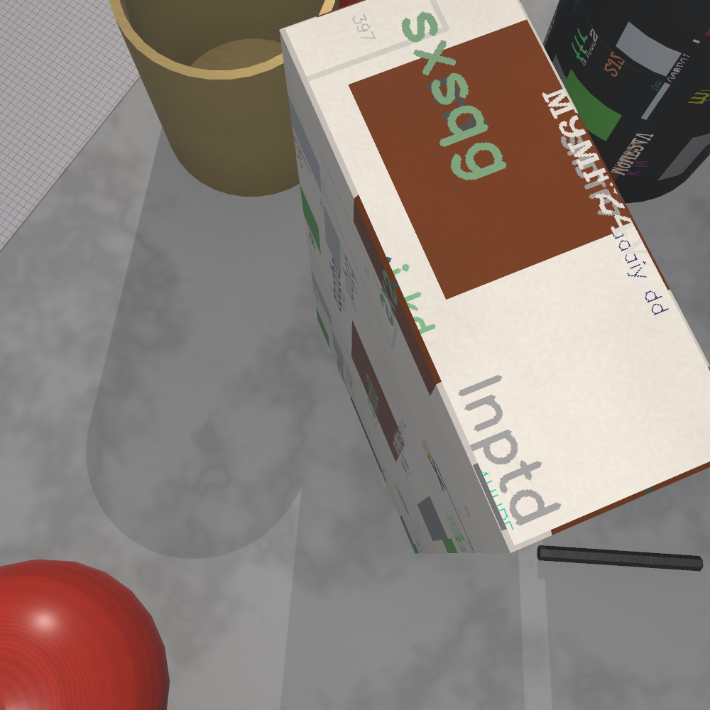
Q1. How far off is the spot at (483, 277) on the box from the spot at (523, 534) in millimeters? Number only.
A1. 39

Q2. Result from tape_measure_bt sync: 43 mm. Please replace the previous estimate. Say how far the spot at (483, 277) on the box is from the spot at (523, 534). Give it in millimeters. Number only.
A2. 43

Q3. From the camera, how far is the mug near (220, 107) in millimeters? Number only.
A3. 286

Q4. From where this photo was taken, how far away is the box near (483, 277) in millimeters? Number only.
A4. 142

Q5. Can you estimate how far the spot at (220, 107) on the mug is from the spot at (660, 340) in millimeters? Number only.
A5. 194

